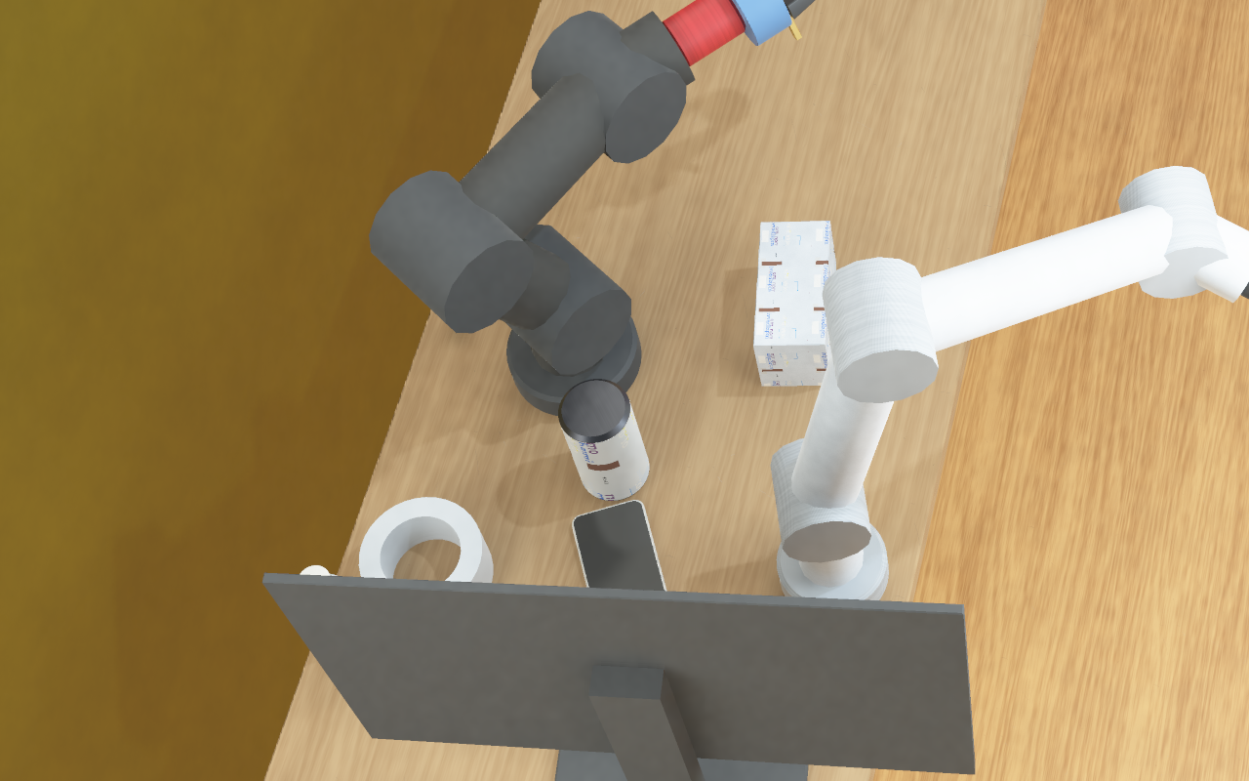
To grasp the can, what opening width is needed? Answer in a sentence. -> The physical width of the can comes out to 0.06 meters.
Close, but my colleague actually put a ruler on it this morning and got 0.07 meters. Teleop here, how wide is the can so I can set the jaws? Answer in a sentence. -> In reality, the can is 0.07 meters wide.
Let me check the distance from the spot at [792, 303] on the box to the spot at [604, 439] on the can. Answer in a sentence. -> A straight line from the spot at [792, 303] on the box to the spot at [604, 439] on the can would be 0.26 meters long.
